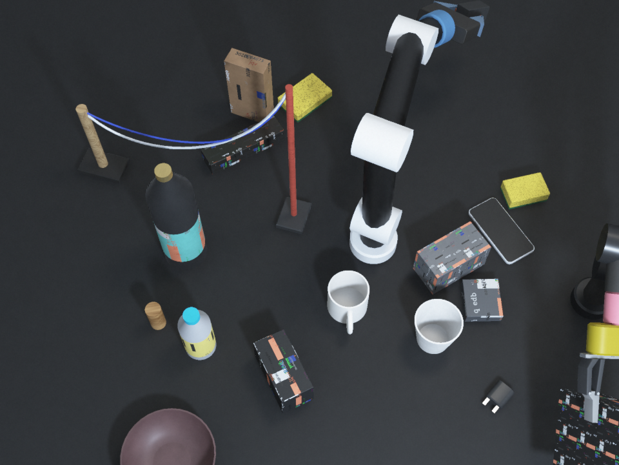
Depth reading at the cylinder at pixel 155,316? 1.61 metres
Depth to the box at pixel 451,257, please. 1.66 metres
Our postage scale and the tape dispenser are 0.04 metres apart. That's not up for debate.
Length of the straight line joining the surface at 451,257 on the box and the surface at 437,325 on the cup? 0.14 metres
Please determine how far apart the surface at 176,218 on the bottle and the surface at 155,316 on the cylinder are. 0.2 metres
